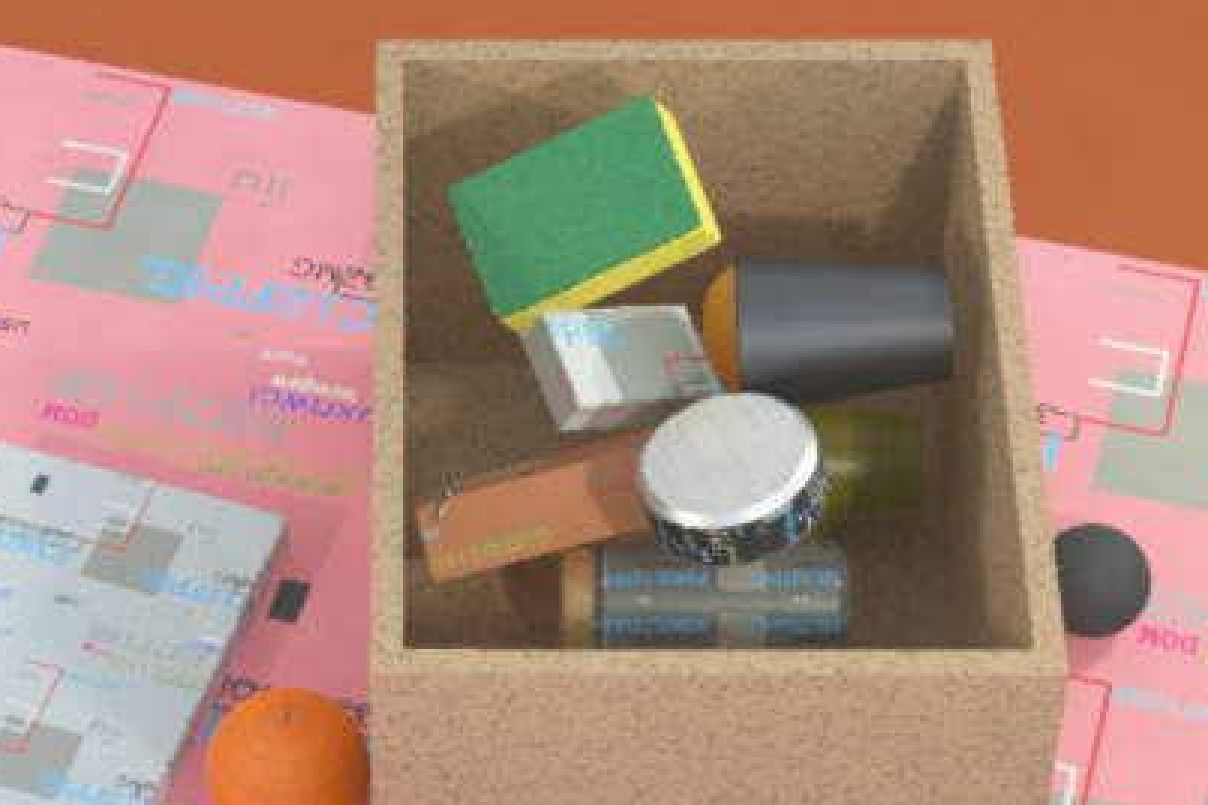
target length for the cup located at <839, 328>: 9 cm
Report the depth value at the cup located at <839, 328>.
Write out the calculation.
True size ≈ 10.0 cm
Edge pixels: (737, 331), (951, 331)
Size in pixels = 951 - 737 = 214 px
Focal length ≈ 4670 px
Distance = focal length × true size / size in pixels = 4670 × 10.0 / 214 = 218.2 cm
